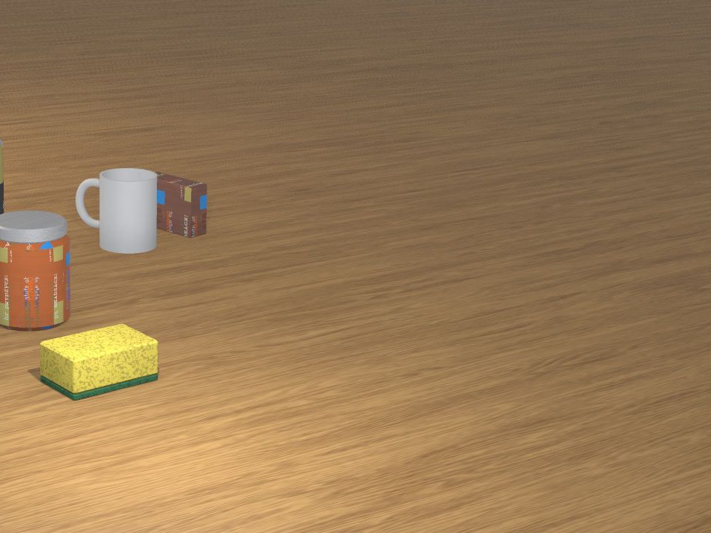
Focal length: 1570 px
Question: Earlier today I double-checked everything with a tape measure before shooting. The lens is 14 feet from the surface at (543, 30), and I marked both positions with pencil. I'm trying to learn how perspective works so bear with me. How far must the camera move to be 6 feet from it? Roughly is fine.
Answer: 8 feet

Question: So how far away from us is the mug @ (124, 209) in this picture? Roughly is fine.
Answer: 7 feet

